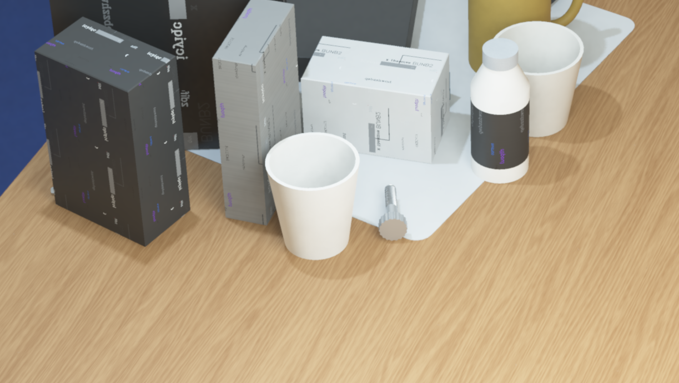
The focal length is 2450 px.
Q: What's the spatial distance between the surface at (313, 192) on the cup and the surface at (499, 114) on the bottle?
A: 0.19 metres
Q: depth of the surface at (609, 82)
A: 2.22 metres
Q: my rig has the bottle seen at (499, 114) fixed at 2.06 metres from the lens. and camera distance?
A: 2.06 metres
